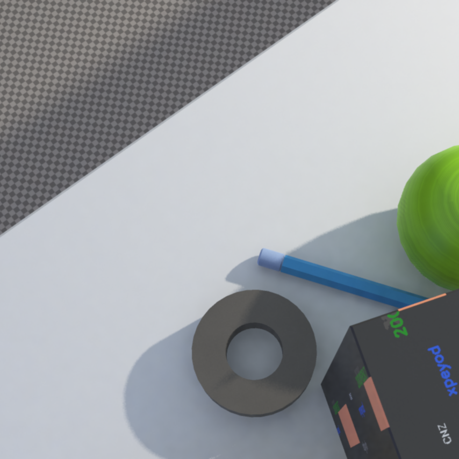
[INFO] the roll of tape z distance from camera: 53.3 cm.
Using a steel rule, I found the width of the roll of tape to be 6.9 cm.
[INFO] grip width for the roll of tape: 6.9 cm.
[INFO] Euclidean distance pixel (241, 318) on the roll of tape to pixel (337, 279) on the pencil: 6.1 cm.
